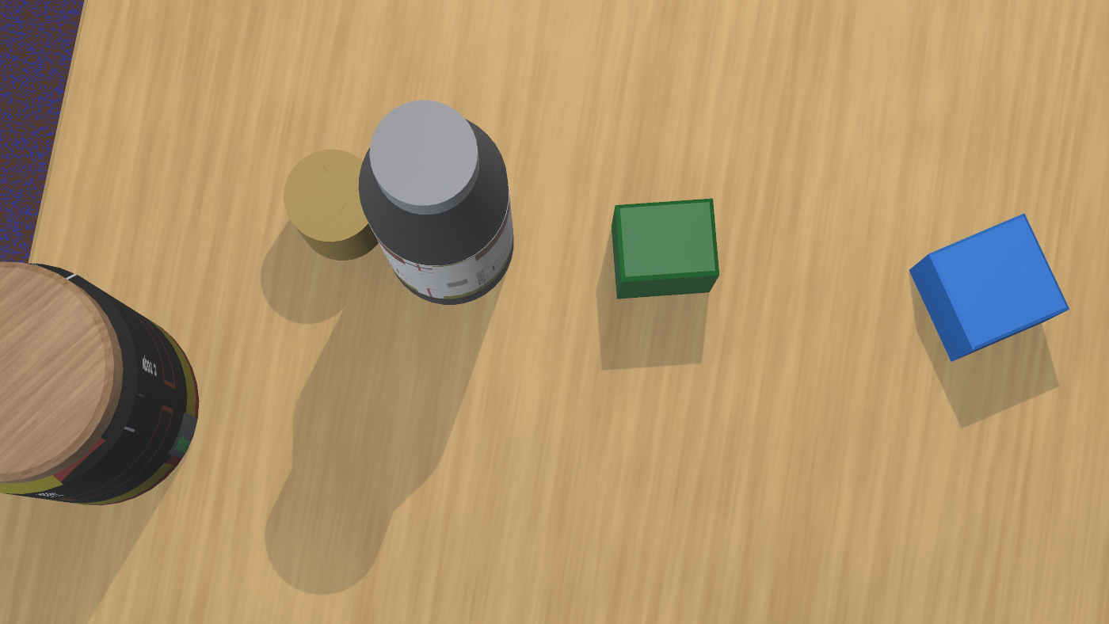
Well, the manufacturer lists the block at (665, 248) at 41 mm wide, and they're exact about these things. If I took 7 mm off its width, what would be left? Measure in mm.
34
